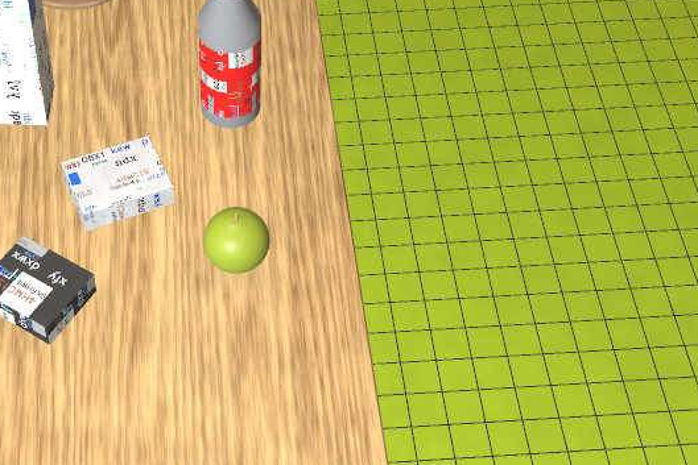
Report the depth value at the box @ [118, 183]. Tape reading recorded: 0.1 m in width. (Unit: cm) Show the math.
True span ≈ 10.0 cm (as stated)
Edge pixels: (71, 197), (164, 167)
Span in pixels = sqrt((164 - 71)^2 + (197 - 167)^2) = 98 px
Focal length ≈ 1380 px
Depth = focal length * true span / span in pixels = 1380 * 10.0 / 98 = 140.8 cm
